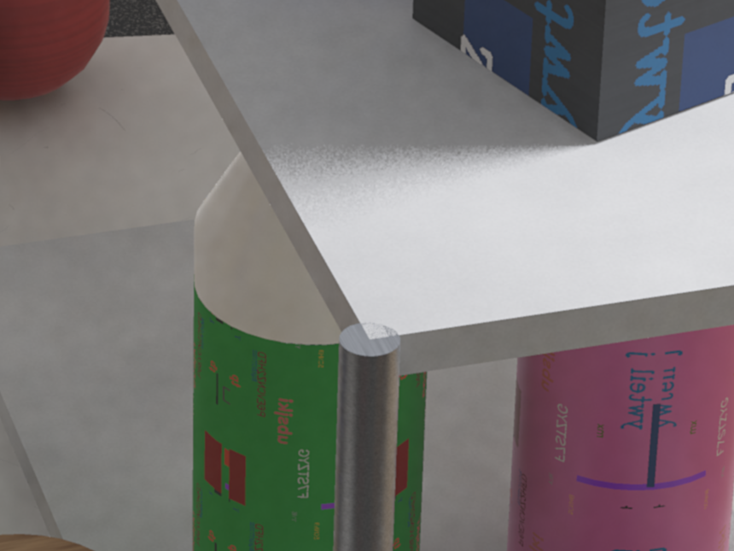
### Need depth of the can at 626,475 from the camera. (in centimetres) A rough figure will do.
120

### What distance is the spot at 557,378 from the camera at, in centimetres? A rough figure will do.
119

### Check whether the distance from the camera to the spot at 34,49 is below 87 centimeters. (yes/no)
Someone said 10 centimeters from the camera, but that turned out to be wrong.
no

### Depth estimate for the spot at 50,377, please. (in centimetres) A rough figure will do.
135

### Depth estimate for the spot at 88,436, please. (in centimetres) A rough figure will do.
132

